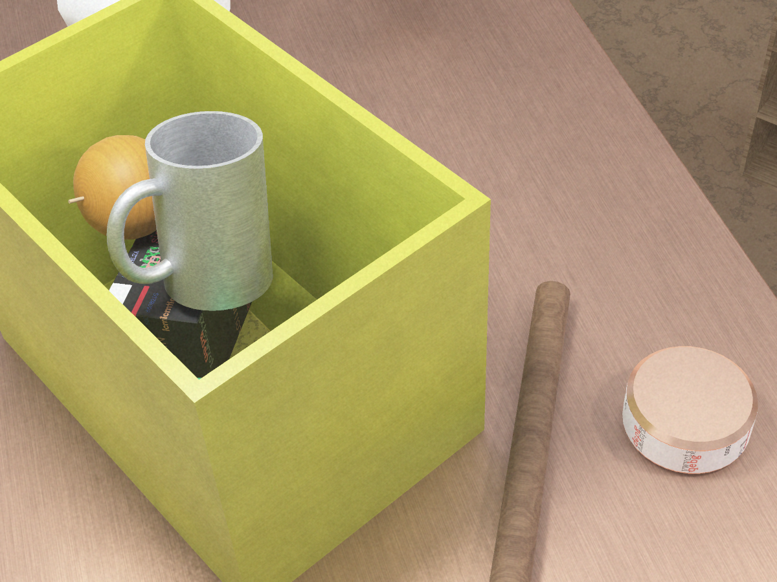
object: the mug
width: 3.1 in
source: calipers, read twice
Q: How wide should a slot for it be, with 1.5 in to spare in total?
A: 4.6 in
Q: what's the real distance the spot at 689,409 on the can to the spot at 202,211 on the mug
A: about 11.1 in
